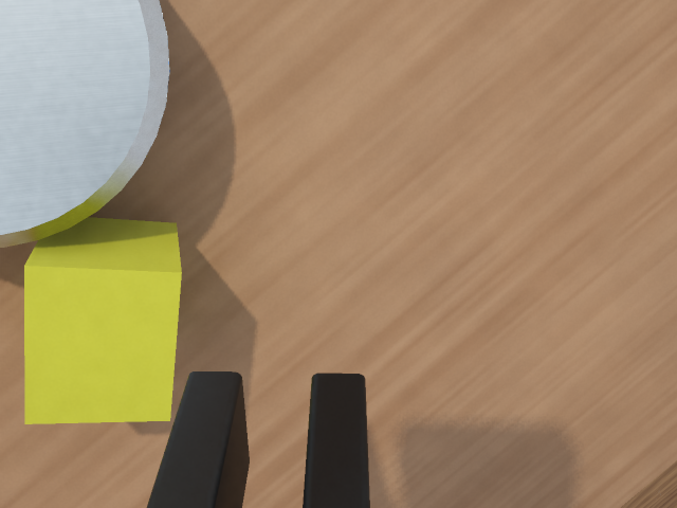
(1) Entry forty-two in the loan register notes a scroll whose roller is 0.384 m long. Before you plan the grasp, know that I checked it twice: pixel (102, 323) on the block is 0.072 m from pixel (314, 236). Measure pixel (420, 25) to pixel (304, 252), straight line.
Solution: 0.075 m
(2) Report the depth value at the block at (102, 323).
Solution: 0.145 m
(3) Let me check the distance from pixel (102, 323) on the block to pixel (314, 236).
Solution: 0.072 m
